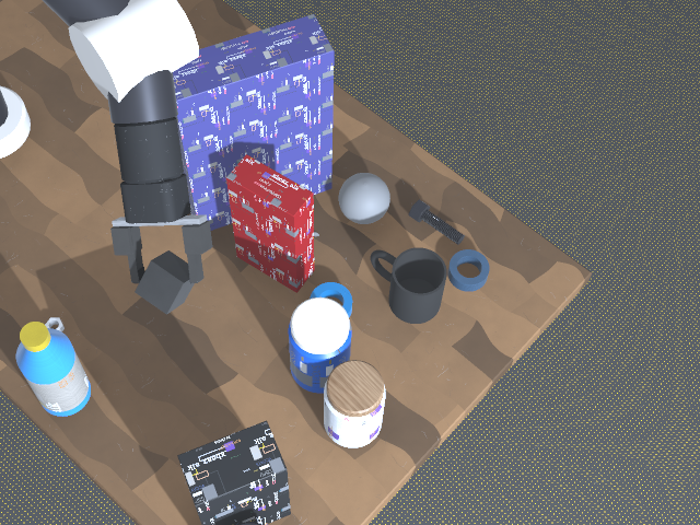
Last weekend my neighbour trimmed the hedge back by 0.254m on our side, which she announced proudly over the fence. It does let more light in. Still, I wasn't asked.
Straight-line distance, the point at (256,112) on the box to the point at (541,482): 1.221m.
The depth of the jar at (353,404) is 1.183m.
